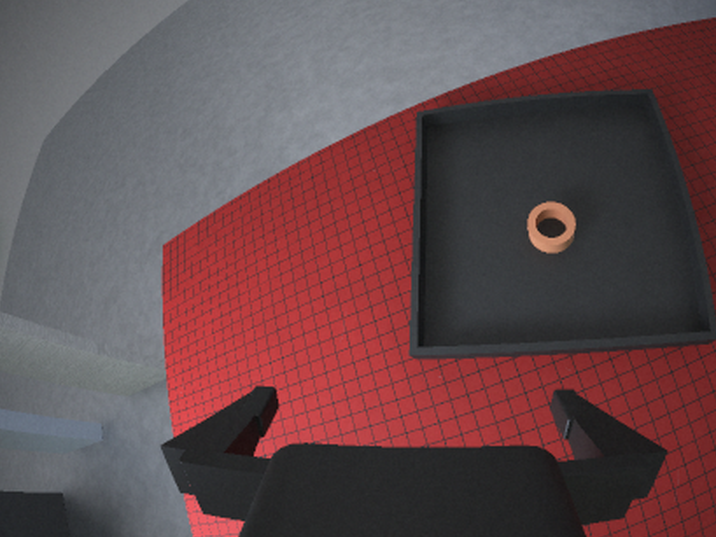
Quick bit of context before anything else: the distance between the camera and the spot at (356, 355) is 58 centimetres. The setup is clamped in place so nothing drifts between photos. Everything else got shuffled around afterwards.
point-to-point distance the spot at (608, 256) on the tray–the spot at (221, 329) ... 64 centimetres
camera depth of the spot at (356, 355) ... 58 centimetres
